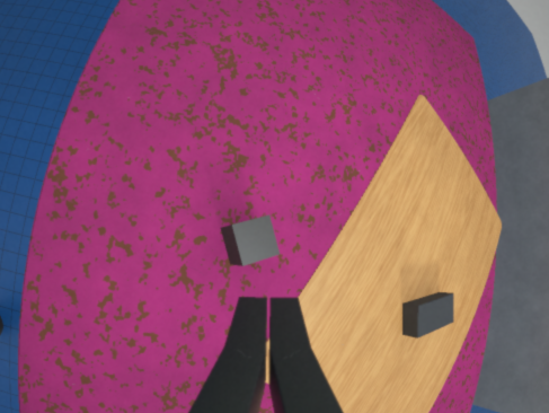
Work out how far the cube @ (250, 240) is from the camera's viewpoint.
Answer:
It's about 0.248 m away.
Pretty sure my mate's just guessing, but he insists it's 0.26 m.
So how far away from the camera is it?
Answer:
Approximately 0.248 m.
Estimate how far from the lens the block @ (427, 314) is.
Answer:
Somewhere near 0.337 m.
